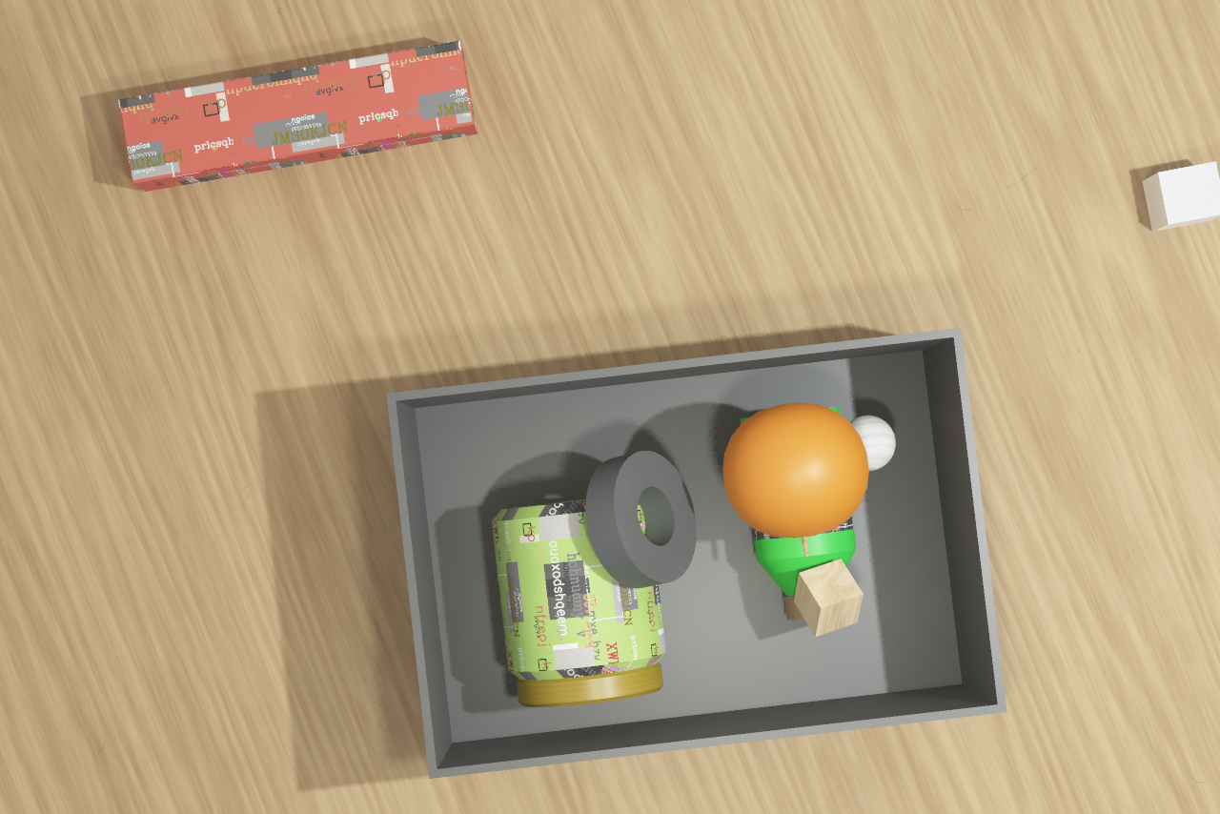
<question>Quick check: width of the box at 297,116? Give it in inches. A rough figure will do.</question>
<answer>Looks like 2 in.</answer>
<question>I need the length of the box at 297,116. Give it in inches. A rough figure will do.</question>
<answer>Approximately 8 in.</answer>
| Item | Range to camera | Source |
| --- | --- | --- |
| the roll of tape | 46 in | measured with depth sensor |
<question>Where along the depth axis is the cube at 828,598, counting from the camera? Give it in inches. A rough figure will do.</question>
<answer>The depth is 47 in.</answer>
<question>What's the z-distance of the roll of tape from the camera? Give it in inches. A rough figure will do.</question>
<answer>The depth is 46 in.</answer>
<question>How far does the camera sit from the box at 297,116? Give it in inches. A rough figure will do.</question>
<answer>49 in from the camera.</answer>
